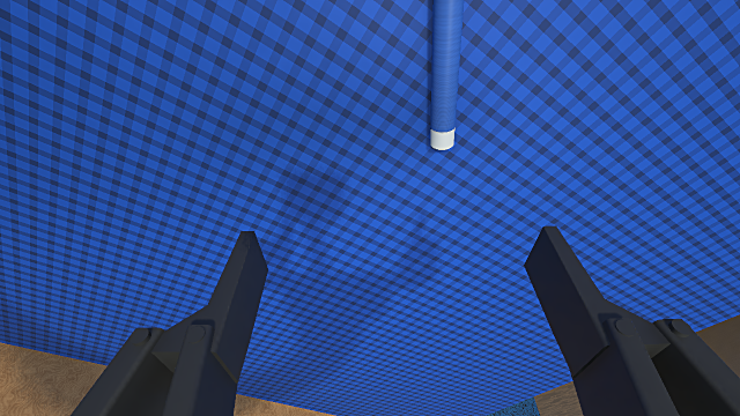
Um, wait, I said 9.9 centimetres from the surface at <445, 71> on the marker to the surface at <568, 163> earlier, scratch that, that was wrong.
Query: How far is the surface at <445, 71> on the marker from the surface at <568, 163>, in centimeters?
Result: 13.5
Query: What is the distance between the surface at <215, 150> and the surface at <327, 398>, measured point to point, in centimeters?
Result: 49
